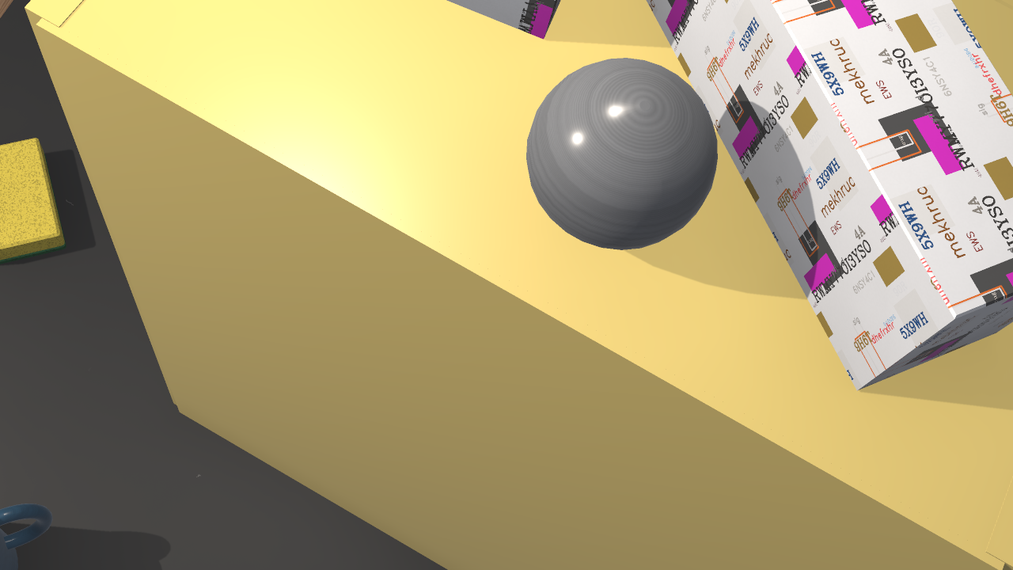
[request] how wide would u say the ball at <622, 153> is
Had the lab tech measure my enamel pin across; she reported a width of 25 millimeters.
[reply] 64 millimeters
